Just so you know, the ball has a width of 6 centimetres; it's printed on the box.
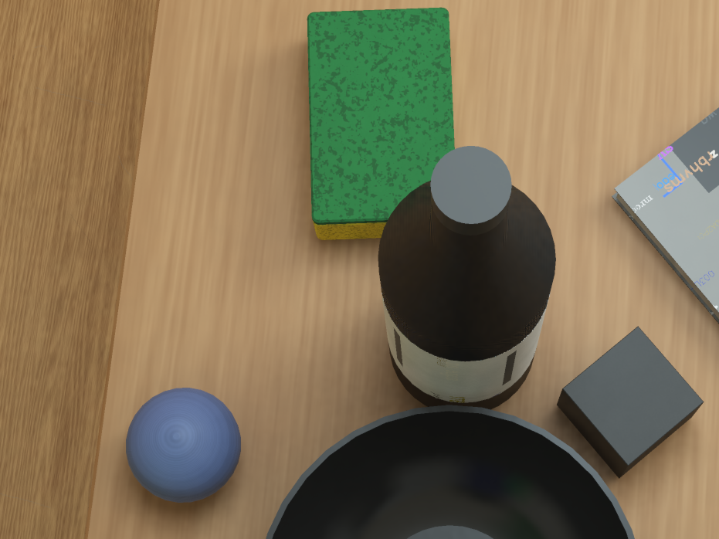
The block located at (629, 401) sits 103 centimetres from the camera.
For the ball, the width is 6 centimetres.
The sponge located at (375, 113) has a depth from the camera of 108 centimetres.
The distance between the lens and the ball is 101 centimetres.
